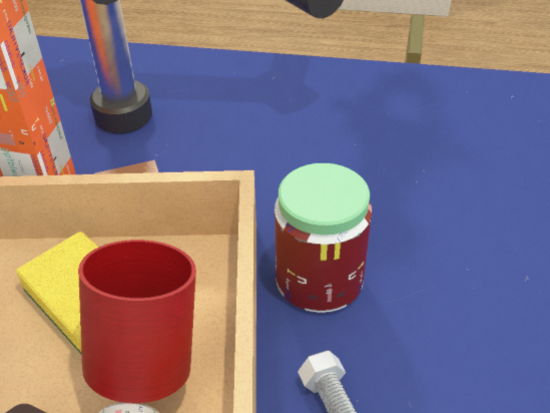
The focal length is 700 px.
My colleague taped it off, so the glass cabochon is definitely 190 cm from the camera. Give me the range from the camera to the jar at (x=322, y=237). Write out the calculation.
Actual span ≈ 13.0 cm
Opposite edges: (323, 163), (323, 311)
Span in pixels = 311 - 163 = 148 px
Distance from the camera = focal length · actual span / span in pixels = 700 · 13.0 / 148 = 61.5 cm
